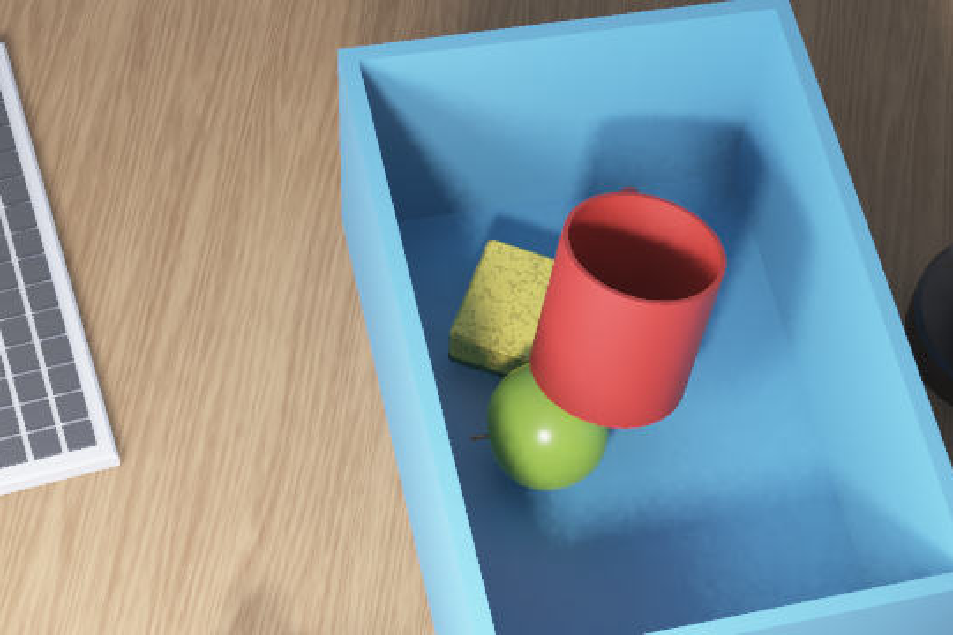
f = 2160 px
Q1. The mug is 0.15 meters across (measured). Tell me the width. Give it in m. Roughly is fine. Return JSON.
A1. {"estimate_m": 0.15}

